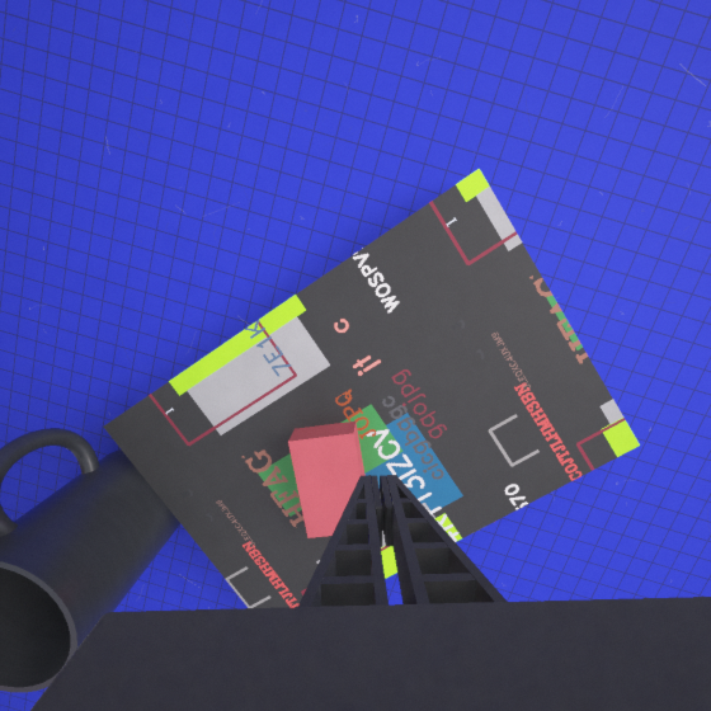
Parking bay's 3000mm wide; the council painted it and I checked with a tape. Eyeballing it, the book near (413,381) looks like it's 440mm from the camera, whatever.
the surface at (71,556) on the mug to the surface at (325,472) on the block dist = 122mm.
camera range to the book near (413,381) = 236mm.
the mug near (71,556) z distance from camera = 202mm.
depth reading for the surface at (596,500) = 279mm.
